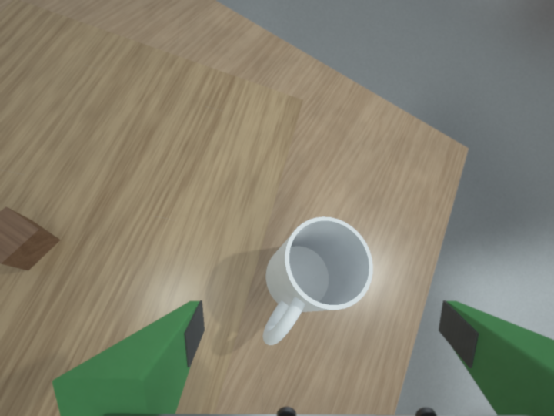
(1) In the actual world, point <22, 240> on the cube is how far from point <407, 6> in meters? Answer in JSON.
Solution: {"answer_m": 2.558}
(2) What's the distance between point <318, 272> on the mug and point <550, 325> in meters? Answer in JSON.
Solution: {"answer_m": 1.601}
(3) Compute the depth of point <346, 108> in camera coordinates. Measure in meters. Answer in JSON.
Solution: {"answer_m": 0.385}
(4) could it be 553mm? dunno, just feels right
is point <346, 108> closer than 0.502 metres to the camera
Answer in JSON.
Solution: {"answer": true}
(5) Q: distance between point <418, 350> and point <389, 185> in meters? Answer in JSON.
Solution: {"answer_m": 1.033}
